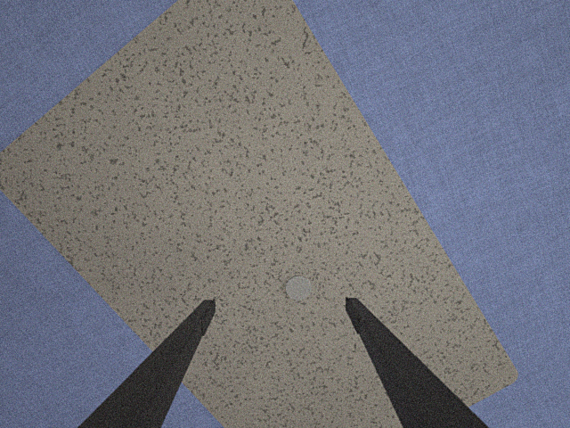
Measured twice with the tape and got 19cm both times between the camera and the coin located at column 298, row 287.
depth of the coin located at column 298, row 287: 19cm
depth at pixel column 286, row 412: 21.5cm
